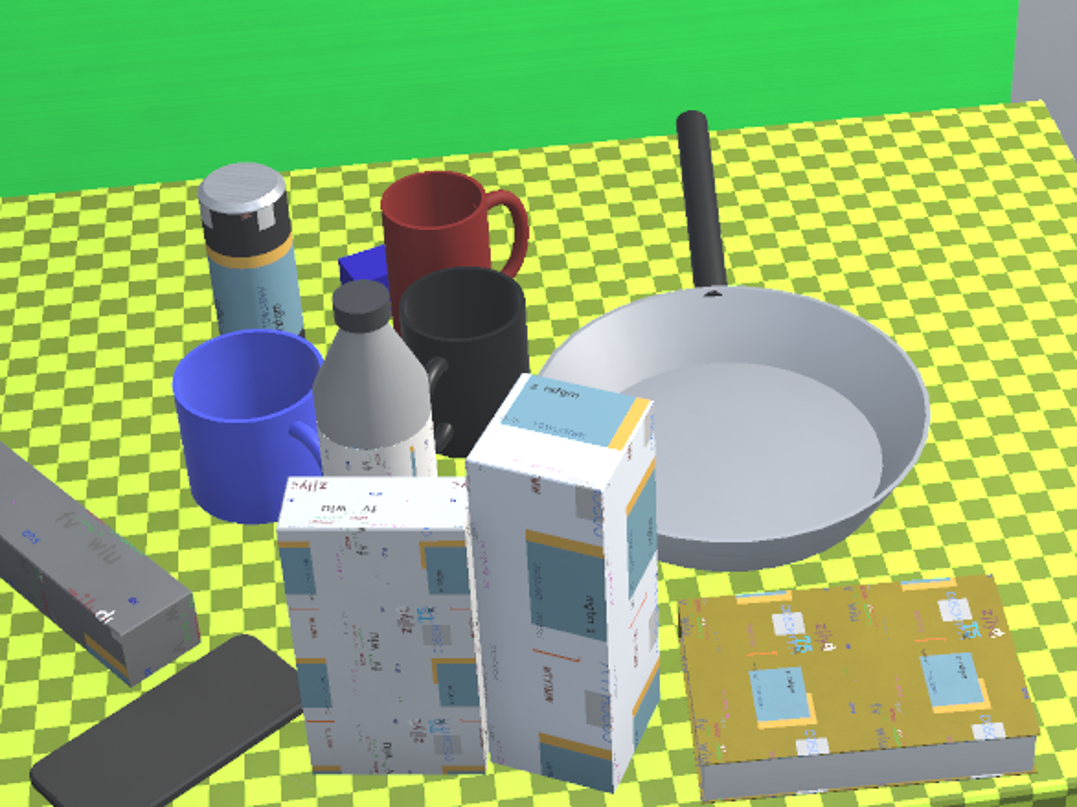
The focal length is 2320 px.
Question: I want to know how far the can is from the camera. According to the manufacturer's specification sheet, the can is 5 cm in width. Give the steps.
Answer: Real span: about 5.0 cm (from the question)
Edges: (208, 259), (292, 247)
Apparent span = sqrt((292 - 208)^2 + (259 - 247)^2) = 85 px
Distance from the camera = focal length * real span / apparent span = 2320 * 5.0 / 85 = 136.5 cm
